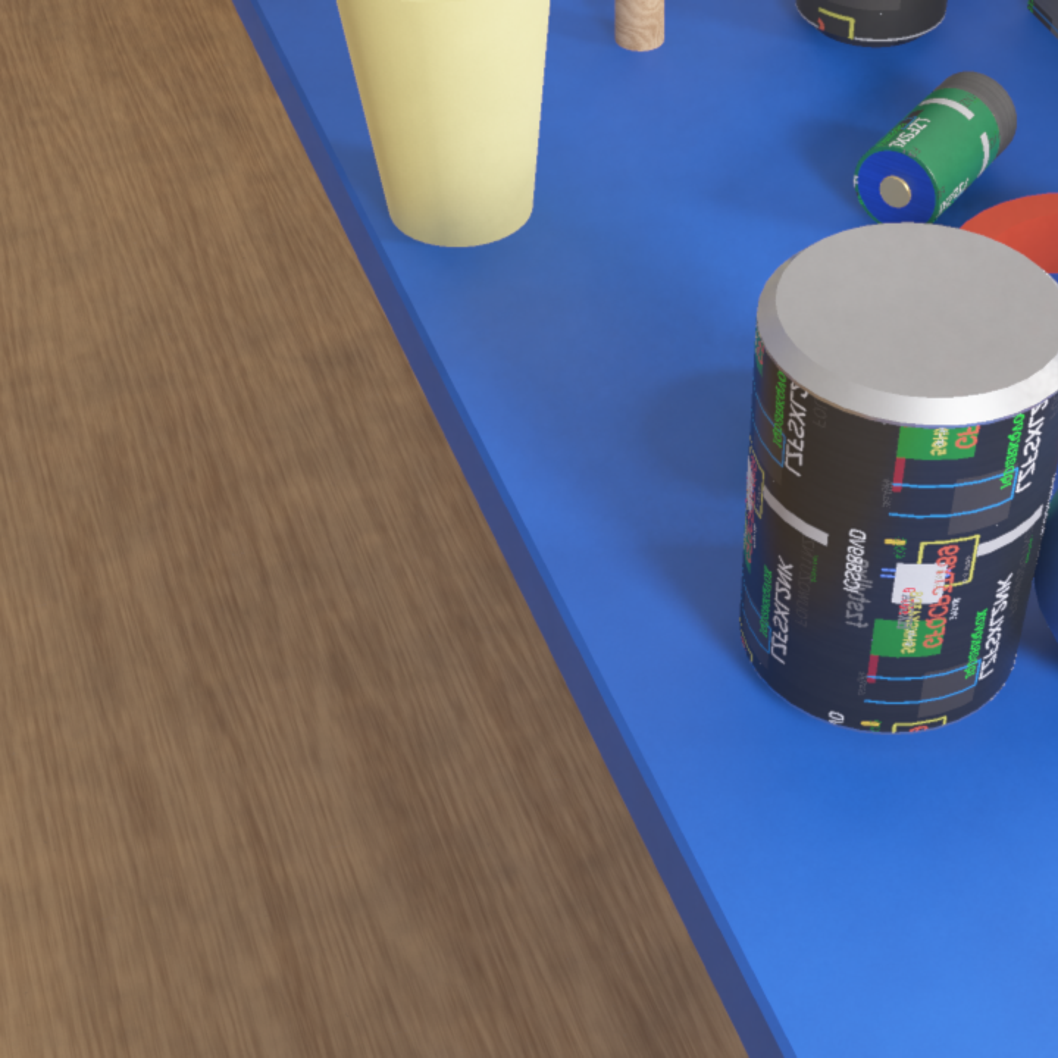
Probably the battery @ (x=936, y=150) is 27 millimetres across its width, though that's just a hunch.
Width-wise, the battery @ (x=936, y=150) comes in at 31 millimetres.
